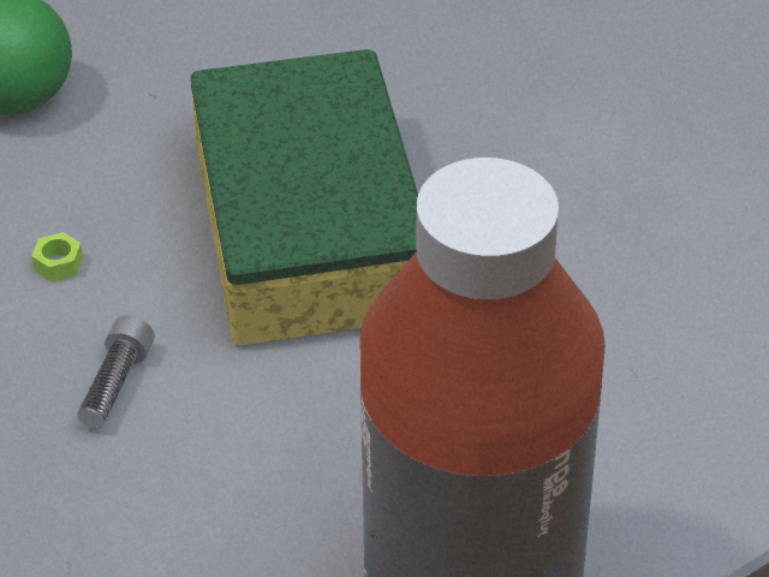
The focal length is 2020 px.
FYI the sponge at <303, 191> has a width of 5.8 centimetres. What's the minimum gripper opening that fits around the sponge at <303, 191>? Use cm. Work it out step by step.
Physical span ≈ 5.8 cm (your figure)
Answer: 5.8 cm
